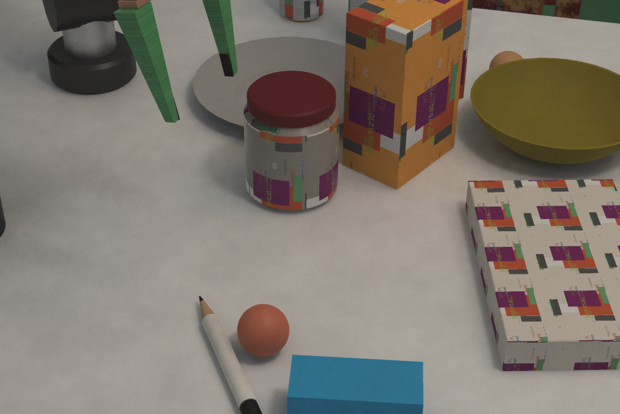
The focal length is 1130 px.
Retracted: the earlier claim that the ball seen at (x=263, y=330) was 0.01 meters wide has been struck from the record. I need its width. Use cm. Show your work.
Depth: about 86.5 cm
Opposite edges: (237, 330), (288, 330)
Size in pixels = 288 - 237 = 51 px
True size = depth * size in pixels / focal length = 86.5 * 51 / 1130 = 3.9 cm
